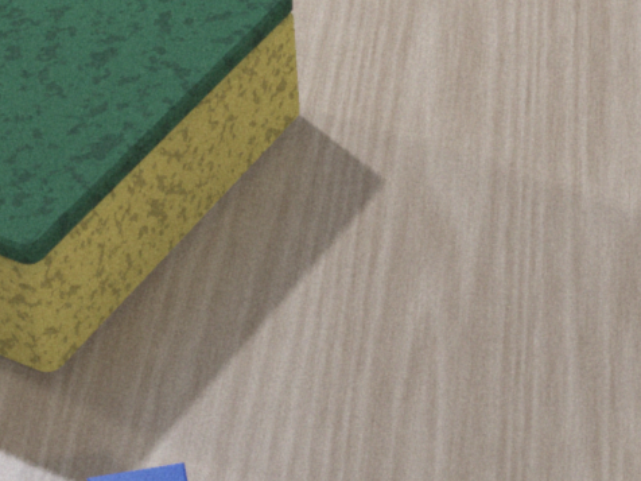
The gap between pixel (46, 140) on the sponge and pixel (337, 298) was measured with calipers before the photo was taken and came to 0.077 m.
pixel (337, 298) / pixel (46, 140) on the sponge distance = 0.077 m
